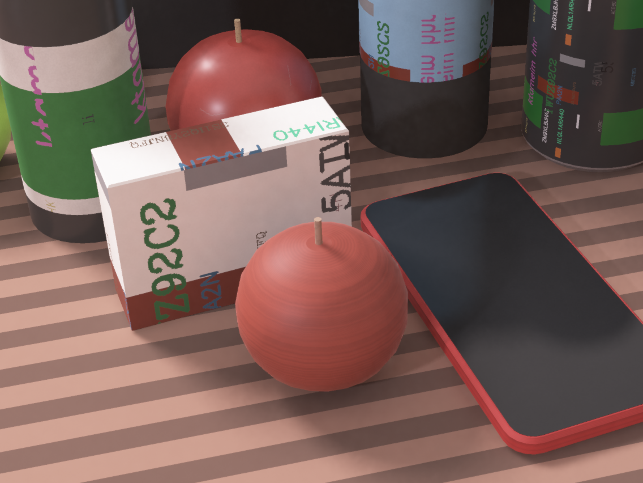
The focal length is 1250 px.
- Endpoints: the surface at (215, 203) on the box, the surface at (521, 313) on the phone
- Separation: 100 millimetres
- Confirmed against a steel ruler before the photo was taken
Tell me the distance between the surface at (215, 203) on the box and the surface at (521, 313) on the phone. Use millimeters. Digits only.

100

